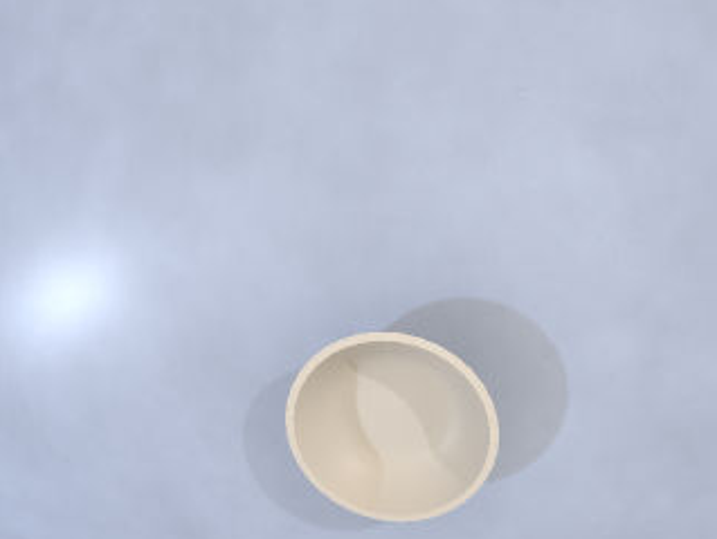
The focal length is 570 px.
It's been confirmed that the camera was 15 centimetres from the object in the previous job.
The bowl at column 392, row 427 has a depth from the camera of 20.6 centimetres.
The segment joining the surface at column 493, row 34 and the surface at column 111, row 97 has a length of 14.3 centimetres.
